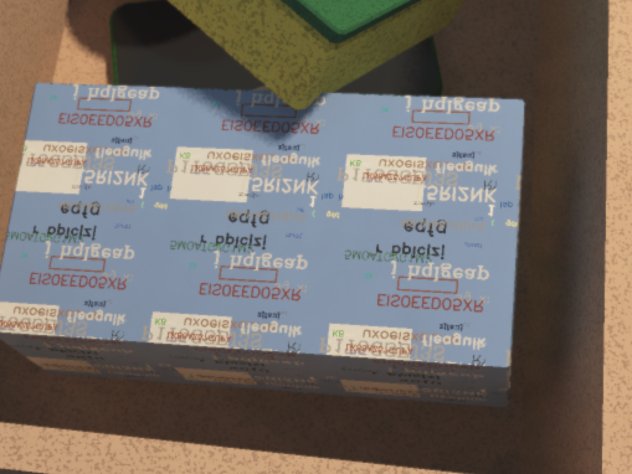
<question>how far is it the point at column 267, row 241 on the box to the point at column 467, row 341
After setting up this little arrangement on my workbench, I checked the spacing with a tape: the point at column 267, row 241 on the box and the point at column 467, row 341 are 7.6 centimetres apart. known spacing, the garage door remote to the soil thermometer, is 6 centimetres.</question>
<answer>7.6 centimetres</answer>
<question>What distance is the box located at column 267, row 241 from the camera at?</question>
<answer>44.3 centimetres</answer>
